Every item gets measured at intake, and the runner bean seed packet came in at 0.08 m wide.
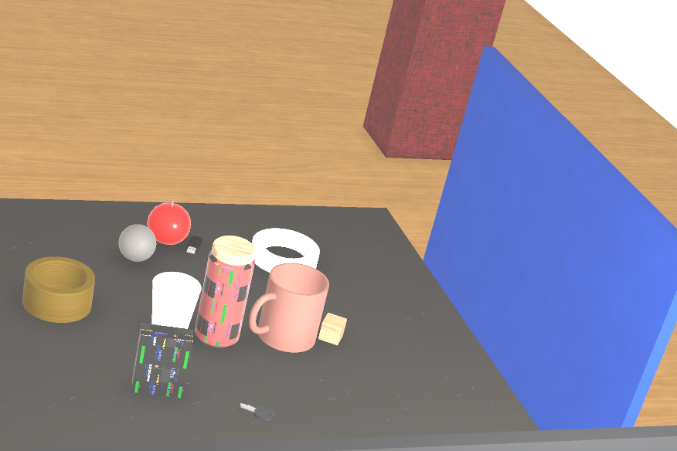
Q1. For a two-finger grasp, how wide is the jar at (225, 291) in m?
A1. approx. 0.06 m

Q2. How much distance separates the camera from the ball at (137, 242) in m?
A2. approx. 2.01 m

